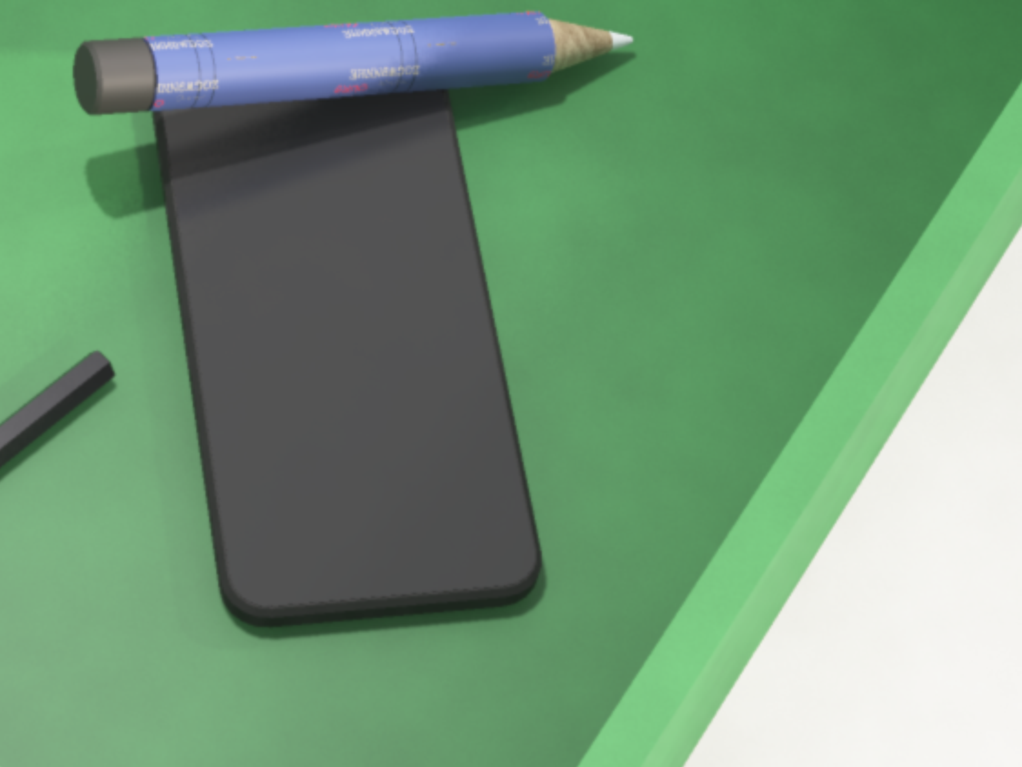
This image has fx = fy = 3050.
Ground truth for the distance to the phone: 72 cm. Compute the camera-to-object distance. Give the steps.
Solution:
Distance ≈ 72.0 cm (from the question)
So the depth is 72.0 cm.
